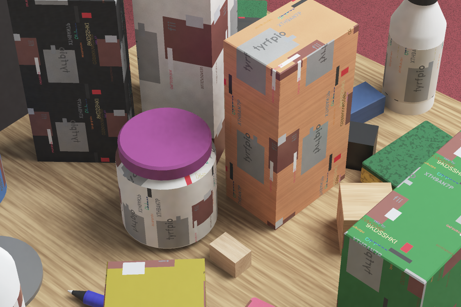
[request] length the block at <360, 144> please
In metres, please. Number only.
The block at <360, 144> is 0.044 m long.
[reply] 0.044
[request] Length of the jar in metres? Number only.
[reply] 0.119
